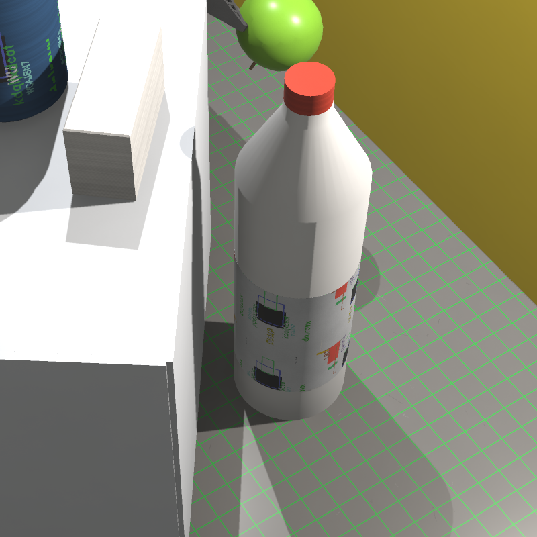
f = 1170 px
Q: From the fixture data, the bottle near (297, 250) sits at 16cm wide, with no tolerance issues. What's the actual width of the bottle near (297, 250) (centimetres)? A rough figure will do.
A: 16cm
